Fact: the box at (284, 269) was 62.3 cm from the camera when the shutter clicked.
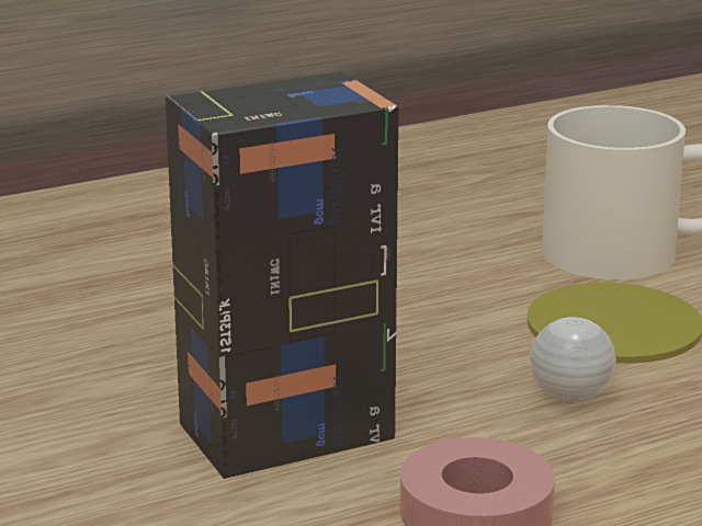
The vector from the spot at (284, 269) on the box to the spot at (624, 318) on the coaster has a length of 20.4 cm.
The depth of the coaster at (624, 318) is 76.6 cm.
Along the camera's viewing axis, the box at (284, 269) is 62.3 cm out.
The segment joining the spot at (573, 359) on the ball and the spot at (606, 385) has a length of 2.1 cm.
